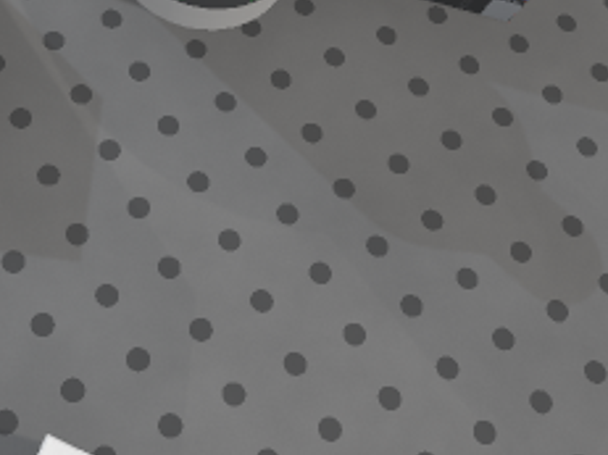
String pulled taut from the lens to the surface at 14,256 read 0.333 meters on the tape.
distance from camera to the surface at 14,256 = 0.333 meters
